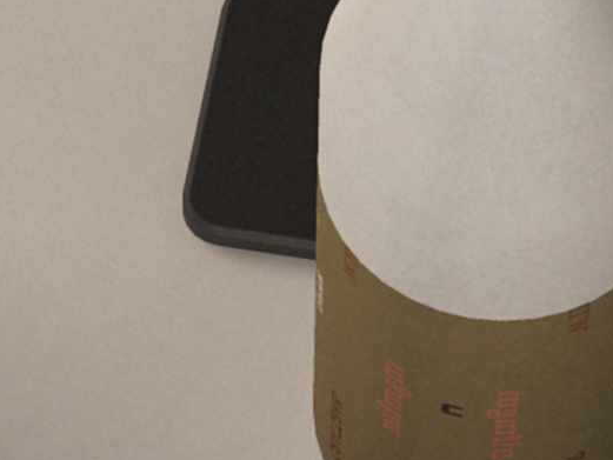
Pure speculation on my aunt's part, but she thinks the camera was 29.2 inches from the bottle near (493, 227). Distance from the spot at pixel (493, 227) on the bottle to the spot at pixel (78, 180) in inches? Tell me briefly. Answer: They're about 9.5 inches apart.
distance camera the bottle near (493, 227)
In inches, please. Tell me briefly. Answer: Somewhere near 35.9 inches.
